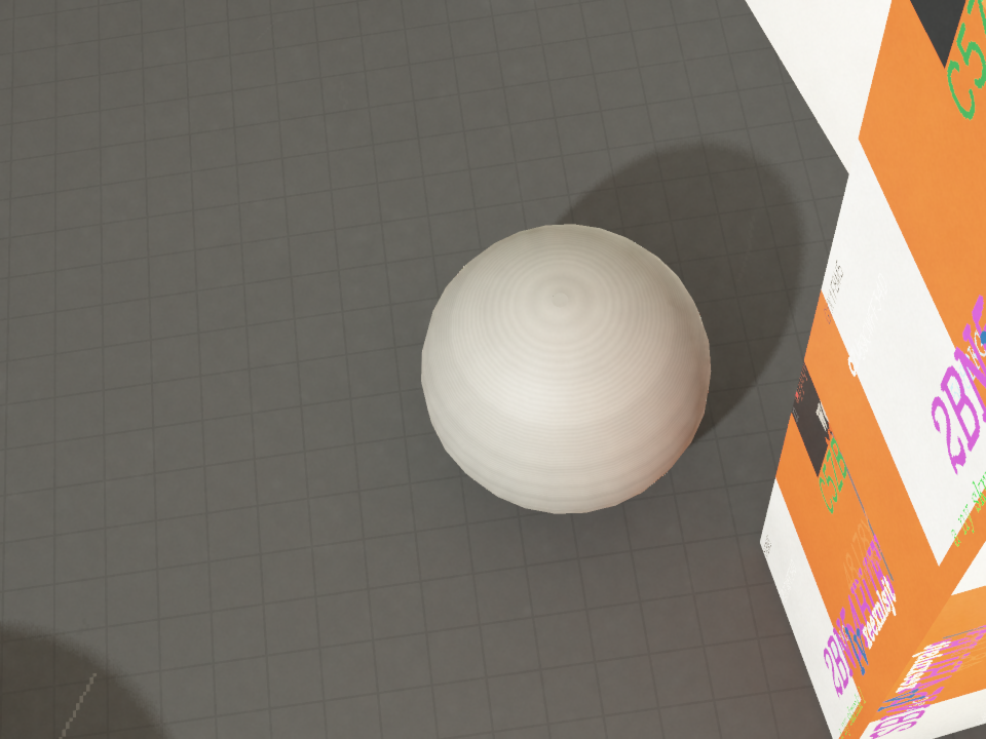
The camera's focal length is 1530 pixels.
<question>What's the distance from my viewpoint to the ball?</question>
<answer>0.272 metres</answer>
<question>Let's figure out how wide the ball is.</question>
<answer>0.055 metres</answer>
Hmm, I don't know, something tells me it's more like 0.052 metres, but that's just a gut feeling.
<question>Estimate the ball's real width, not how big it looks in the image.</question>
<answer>0.055 metres</answer>
